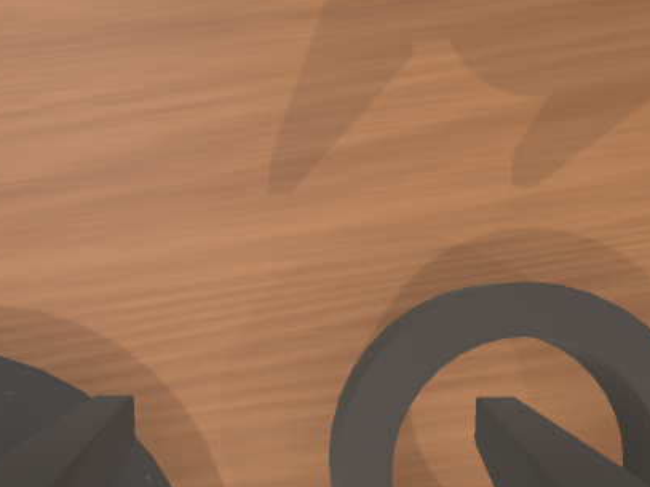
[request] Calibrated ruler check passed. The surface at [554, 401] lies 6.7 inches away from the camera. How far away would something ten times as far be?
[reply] 67 inches.
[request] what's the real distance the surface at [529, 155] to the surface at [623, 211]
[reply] About 1 inch.
